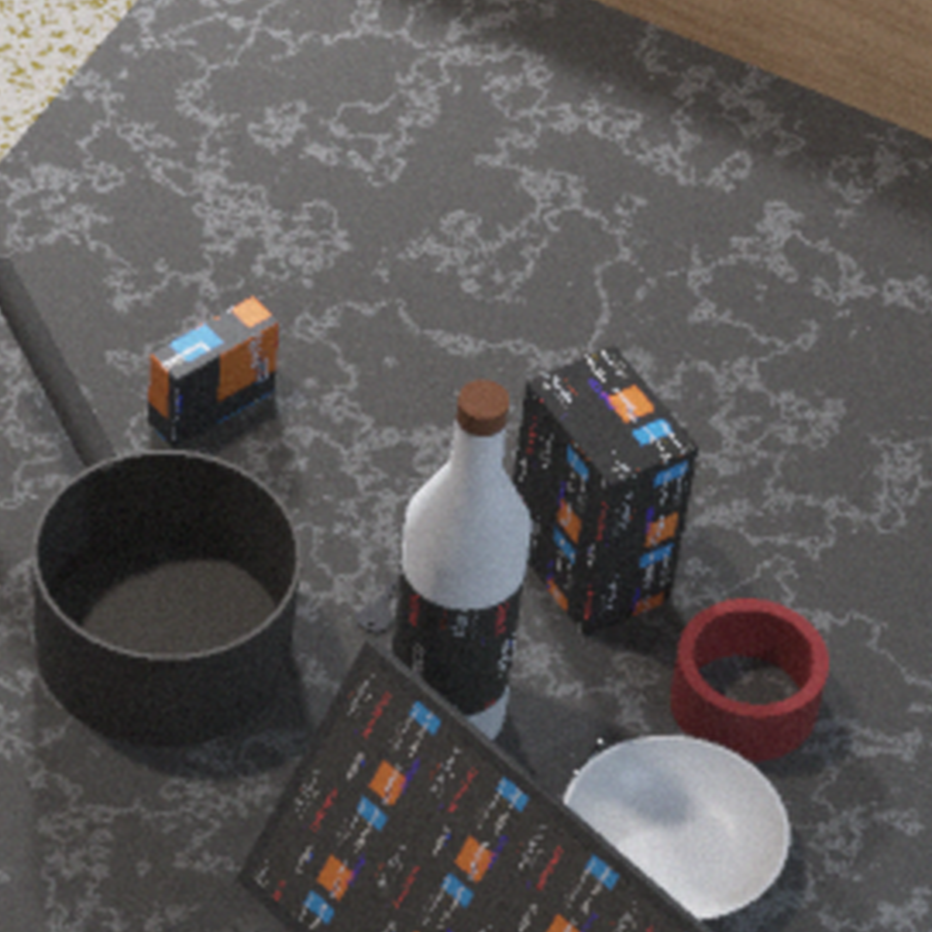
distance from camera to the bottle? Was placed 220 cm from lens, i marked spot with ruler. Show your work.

Depth = 220.0 cm (your figure)
So the depth is 220.0 cm.
